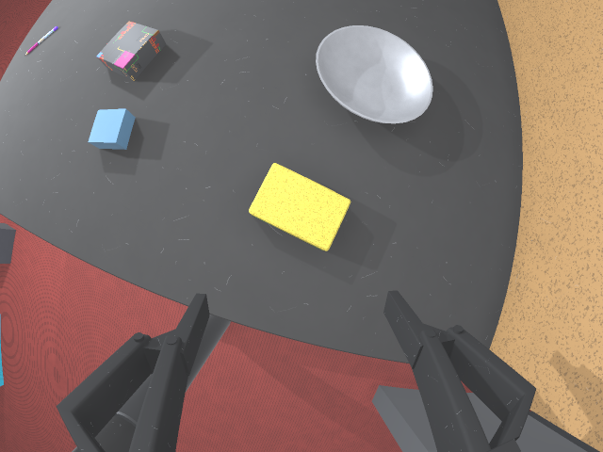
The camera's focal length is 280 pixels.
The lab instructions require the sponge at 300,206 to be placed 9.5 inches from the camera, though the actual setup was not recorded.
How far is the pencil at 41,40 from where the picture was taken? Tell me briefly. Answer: 12.5 inches from the camera.
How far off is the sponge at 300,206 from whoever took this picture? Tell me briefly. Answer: Roughly 12.3 inches.
